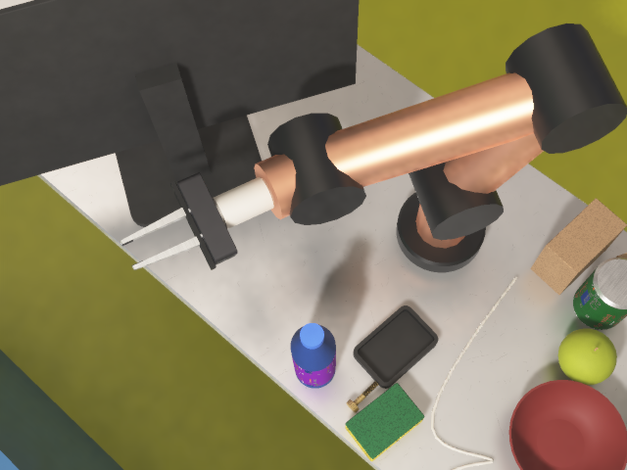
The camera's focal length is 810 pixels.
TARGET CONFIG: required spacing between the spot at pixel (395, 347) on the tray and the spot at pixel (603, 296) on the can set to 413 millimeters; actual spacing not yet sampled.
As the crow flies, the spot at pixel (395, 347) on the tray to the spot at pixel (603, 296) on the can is 296 millimeters.
